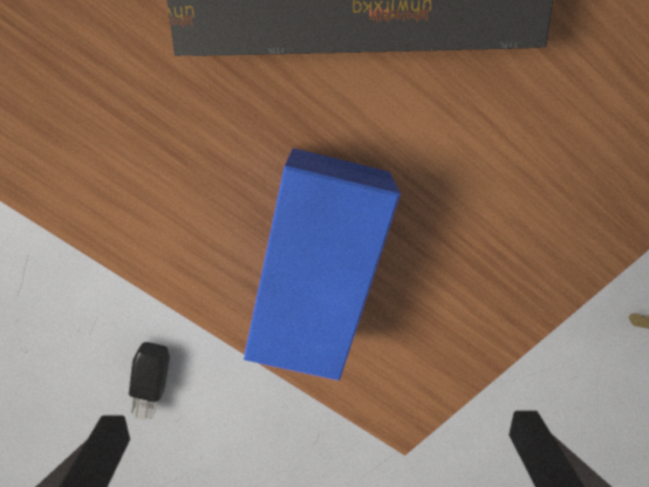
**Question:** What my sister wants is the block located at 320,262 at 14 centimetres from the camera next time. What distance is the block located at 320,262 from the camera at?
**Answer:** 18 centimetres

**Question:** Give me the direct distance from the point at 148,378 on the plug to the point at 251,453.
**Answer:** 8 centimetres

